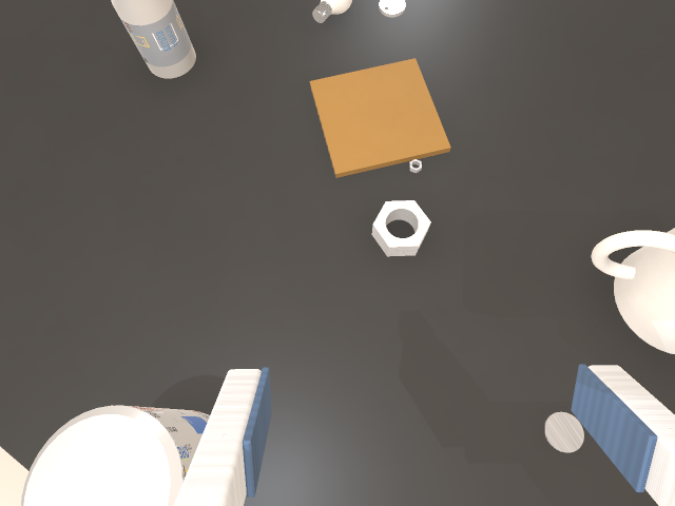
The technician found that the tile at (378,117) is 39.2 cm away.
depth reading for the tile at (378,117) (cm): 39.2
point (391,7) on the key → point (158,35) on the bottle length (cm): 22.2
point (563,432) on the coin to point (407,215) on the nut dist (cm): 18.7
